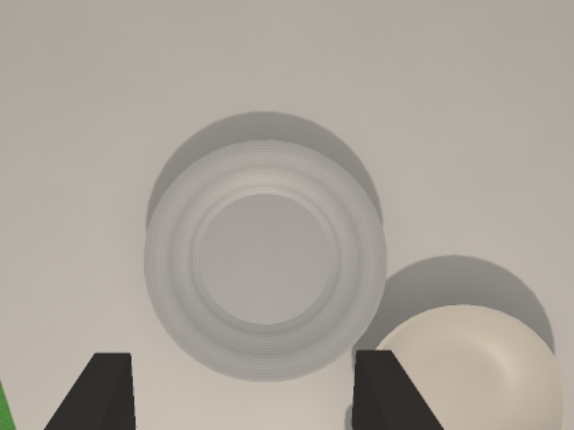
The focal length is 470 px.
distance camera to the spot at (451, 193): 33 cm
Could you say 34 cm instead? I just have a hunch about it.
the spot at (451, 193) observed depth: 33 cm
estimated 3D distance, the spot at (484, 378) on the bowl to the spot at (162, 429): 22 cm
